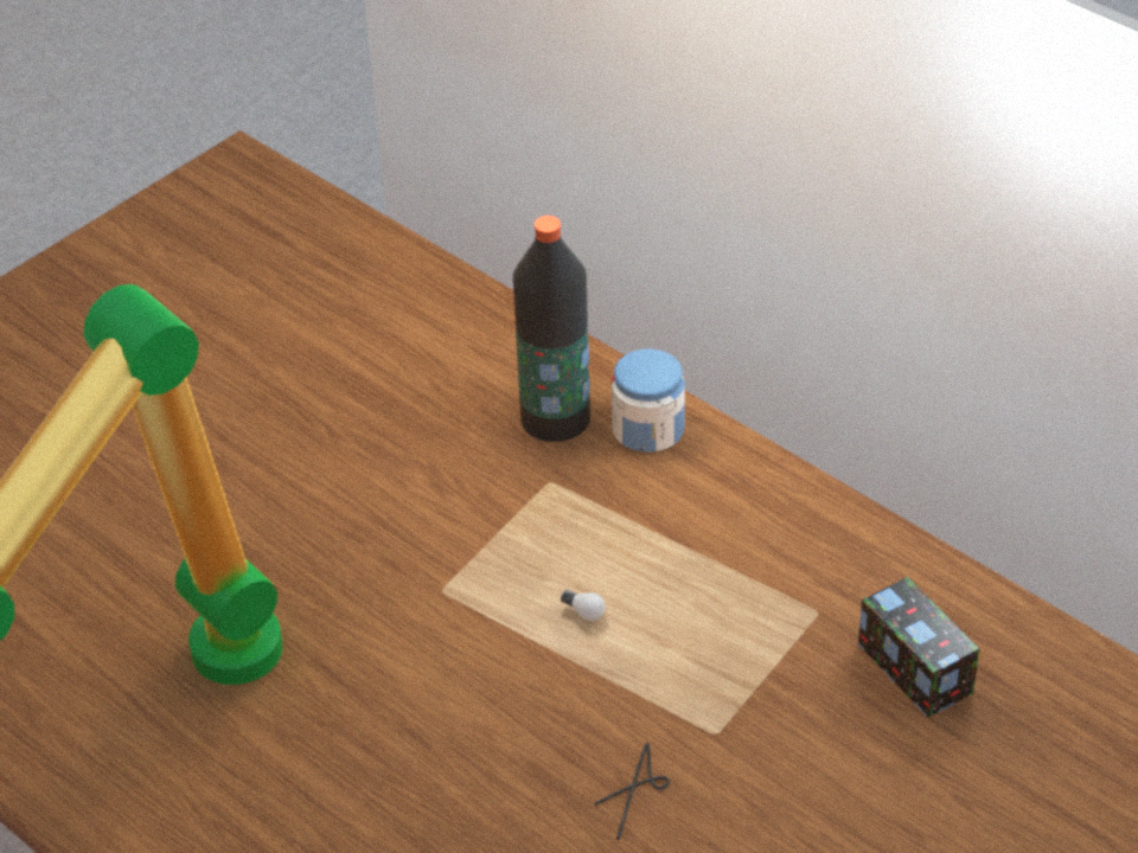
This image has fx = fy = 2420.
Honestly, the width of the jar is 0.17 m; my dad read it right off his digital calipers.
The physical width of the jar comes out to 0.17 m.
